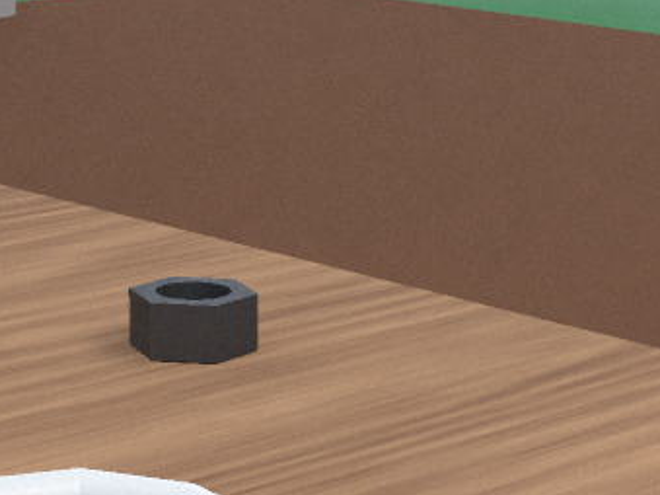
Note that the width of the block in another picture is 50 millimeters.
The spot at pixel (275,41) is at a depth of 5300 millimeters.
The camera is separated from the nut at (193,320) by 323 millimeters.
